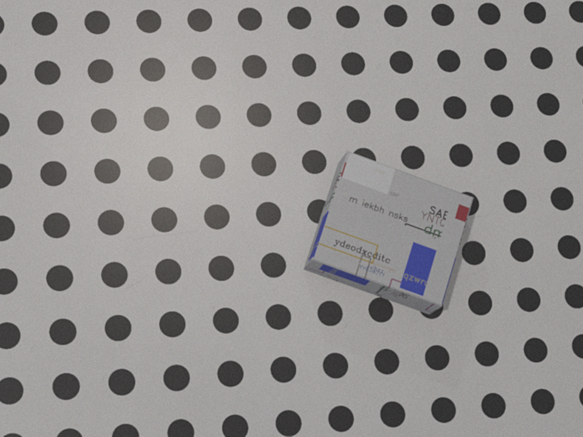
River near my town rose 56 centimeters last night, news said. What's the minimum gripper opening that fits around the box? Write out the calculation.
Depth ≈ 93.3 cm
Opposite edges: (323, 209), (455, 256)
Span in the image = √((455 - 323)² + (256 - 209)²) = 140 px
Focal length ≈ 1550 px
True span = depth · span in the image / focal length = 93.3 · 140 / 1550 = 8.4 cm
